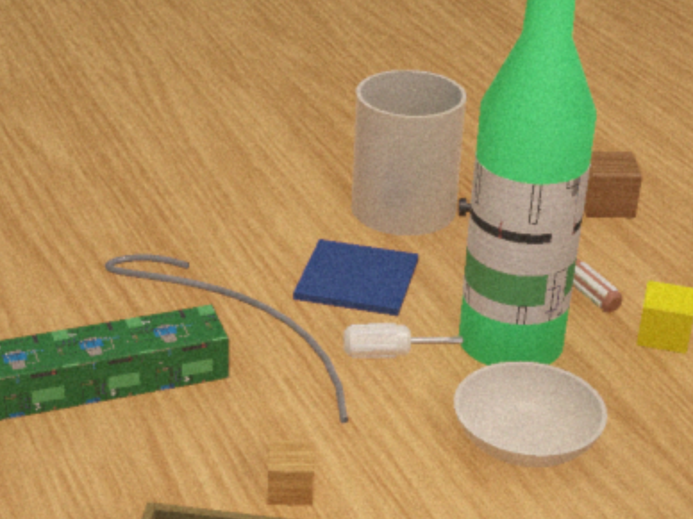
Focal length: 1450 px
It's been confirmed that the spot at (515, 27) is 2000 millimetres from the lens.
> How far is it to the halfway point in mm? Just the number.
1000
